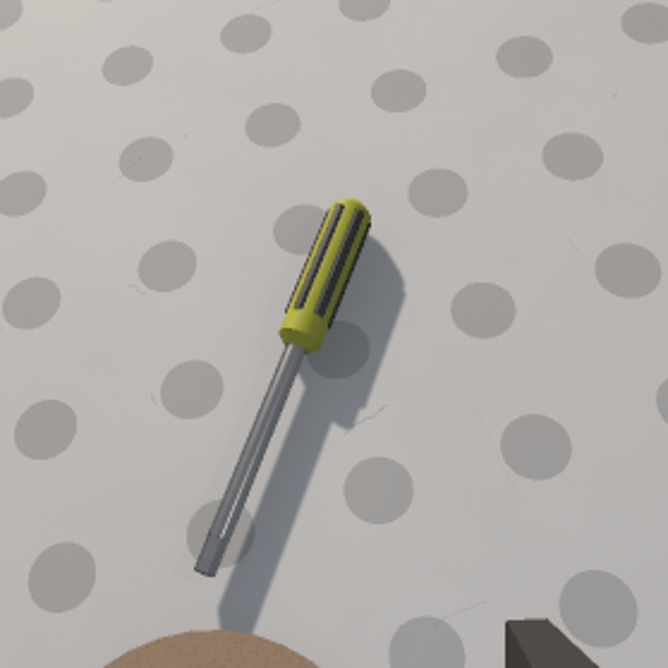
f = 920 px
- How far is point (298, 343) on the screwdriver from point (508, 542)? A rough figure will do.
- approximately 8cm
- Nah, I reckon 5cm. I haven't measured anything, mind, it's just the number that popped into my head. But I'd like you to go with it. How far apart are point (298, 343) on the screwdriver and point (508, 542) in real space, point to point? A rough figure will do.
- approximately 8cm
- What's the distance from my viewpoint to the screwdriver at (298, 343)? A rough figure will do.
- approximately 27cm
